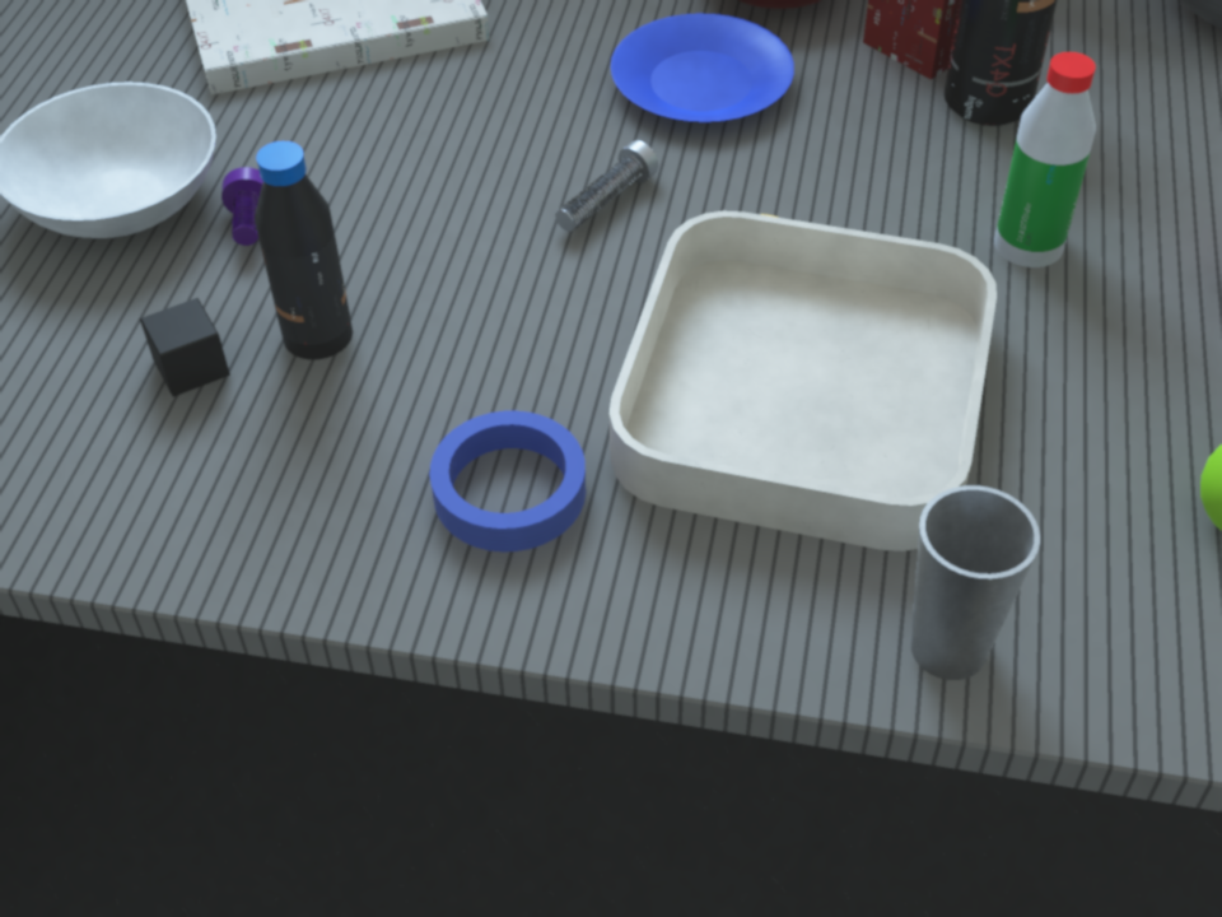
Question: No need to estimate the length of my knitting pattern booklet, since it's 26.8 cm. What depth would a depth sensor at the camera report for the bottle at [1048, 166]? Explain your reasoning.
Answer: True size ≈ 16.5 cm
Edge pixels: (1023, 265), (1076, 53)
Size in pixels = sqrt((1076 - 1023)^2 + (265 - 53)^2) = 219 px
Focal length ≈ 1570 px
Depth = focal length * true size / size in pixels = 1570 * 16.5 / 219 = 118.3 cm
